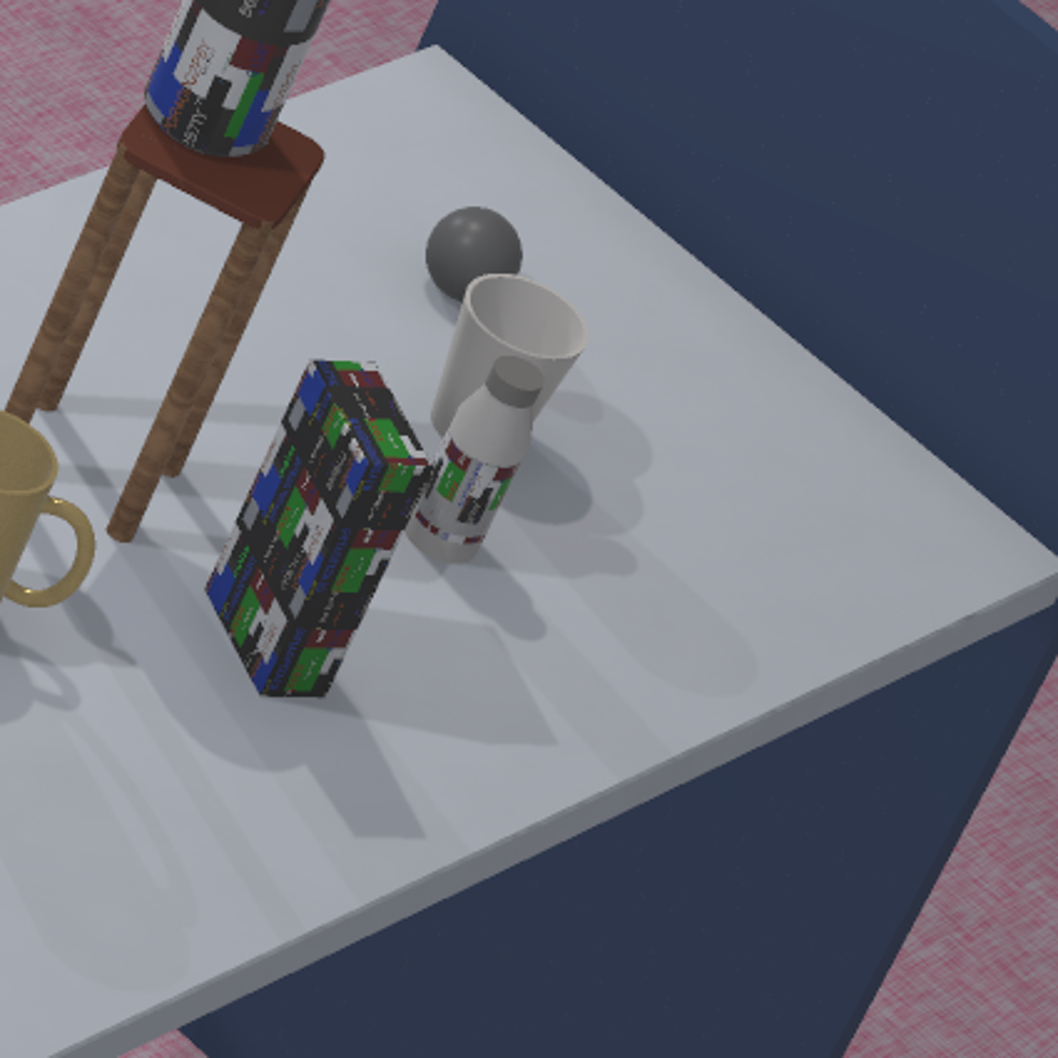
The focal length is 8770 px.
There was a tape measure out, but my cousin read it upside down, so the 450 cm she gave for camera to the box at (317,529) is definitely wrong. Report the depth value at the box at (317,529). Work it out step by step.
Actual size ≈ 17.9 cm
Edge pixels: (251, 675), (385, 383)
Size in the image = sqrt((385 - 251)^2 + (675 - 383)^2) = 321 px
Depth = focal length * actual size / size in the image = 8770 * 17.9 / 321 = 489.0 cm
